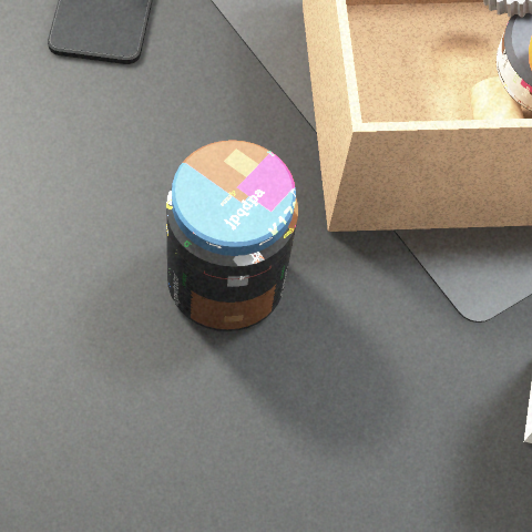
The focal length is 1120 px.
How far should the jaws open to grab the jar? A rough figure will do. ~7 centimetres
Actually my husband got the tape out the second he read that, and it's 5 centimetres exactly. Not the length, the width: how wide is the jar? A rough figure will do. 5 centimetres
